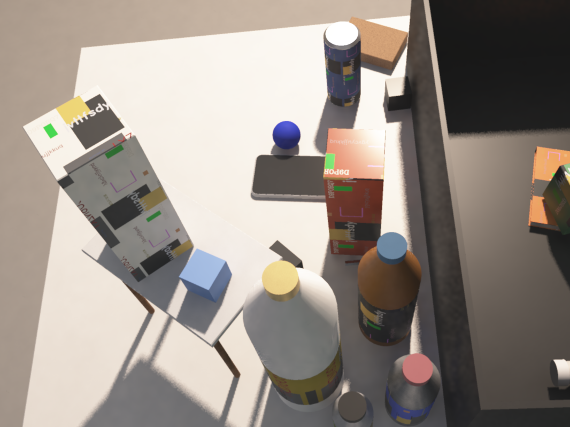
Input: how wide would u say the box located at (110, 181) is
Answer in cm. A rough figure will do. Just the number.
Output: 7
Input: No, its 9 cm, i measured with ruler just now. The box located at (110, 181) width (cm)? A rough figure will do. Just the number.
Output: 9
